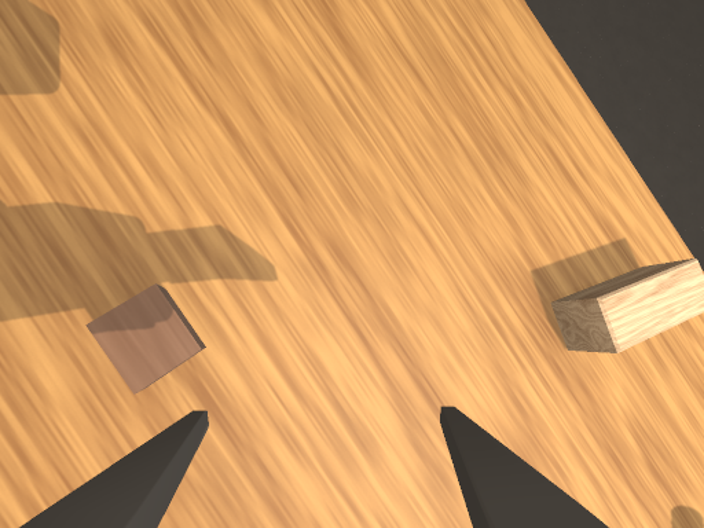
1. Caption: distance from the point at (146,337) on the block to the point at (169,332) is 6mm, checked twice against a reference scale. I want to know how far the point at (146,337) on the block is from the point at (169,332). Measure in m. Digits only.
0.006
